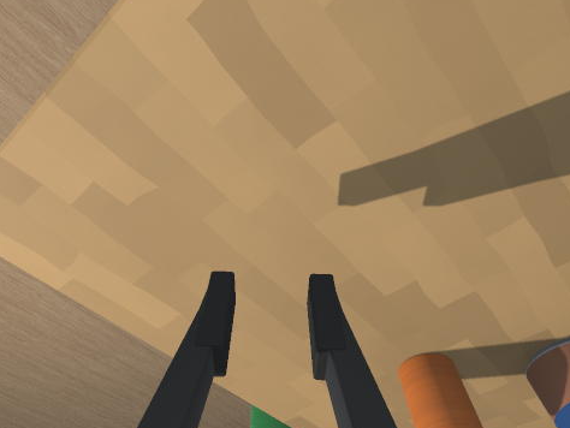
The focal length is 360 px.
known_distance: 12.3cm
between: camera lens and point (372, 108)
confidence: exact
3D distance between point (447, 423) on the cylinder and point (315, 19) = 18.7cm
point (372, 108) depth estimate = 12.3cm
